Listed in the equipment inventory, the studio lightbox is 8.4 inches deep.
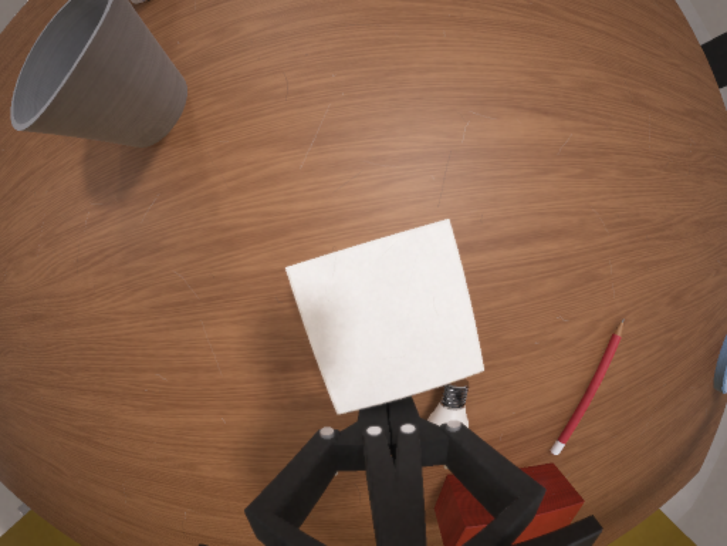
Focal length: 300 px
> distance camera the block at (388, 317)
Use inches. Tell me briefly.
Close to 3.8 inches.
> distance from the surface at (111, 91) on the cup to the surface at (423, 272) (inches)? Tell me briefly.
That's roughly 6 inches.
